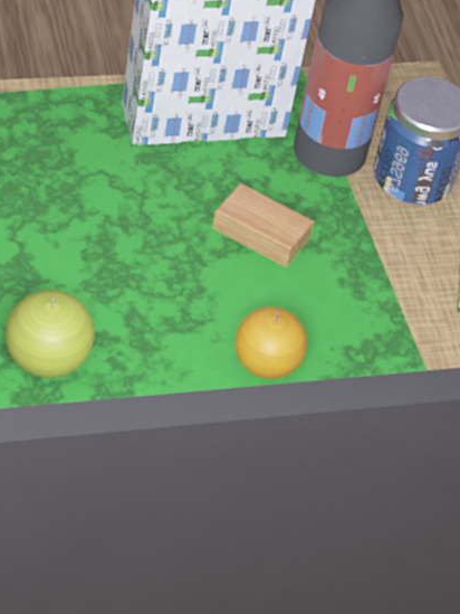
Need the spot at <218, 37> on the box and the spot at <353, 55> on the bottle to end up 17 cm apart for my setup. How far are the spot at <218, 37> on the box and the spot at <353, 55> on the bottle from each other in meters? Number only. 0.13
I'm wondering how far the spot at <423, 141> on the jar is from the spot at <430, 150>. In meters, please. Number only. 0.01
